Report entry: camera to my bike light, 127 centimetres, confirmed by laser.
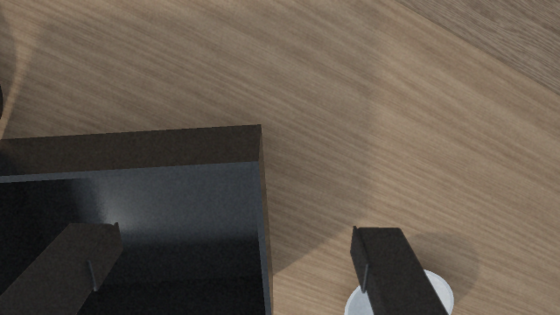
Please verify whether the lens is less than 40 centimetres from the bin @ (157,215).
Yes.
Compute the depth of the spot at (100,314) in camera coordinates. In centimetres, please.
28 centimetres.
